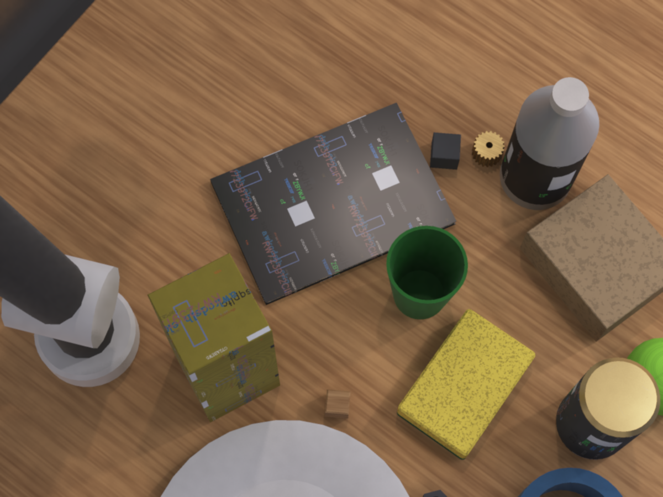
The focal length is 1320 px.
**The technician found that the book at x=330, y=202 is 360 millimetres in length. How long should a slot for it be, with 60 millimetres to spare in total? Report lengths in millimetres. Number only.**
420

